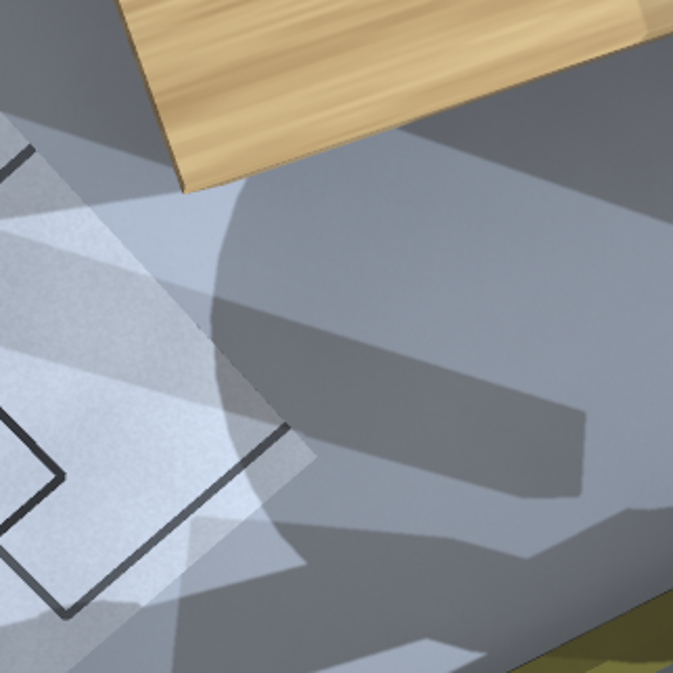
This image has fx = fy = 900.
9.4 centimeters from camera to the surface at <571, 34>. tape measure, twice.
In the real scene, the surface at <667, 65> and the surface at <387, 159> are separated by 4.9 centimeters, point to point.
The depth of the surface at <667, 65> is 14.5 centimeters.
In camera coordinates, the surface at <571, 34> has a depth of 9.4 centimeters.
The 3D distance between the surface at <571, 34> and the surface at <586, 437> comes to 8.2 centimeters.
